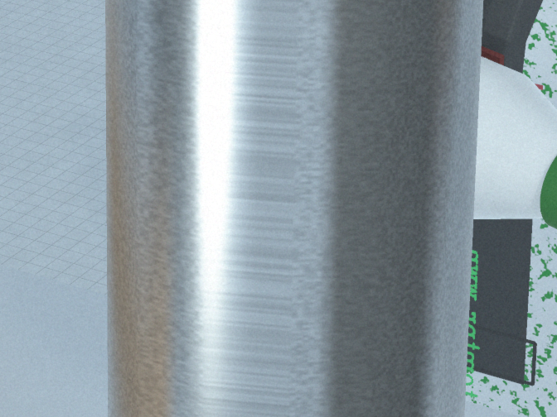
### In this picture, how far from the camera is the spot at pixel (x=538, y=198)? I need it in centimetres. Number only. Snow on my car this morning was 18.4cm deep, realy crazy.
68.5

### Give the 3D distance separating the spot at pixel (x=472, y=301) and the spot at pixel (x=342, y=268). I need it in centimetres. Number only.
177.9

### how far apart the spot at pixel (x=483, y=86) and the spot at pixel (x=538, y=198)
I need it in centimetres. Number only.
3.9

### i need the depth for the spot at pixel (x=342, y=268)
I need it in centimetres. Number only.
33.5

